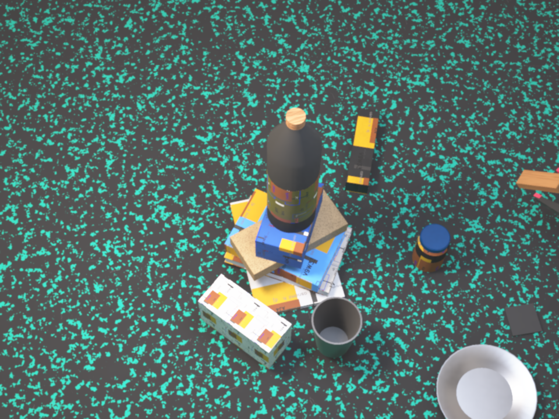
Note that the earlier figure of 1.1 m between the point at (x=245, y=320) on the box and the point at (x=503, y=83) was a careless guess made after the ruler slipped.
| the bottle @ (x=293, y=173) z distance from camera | 1.5 m |
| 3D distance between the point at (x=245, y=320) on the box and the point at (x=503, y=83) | 0.8 m |
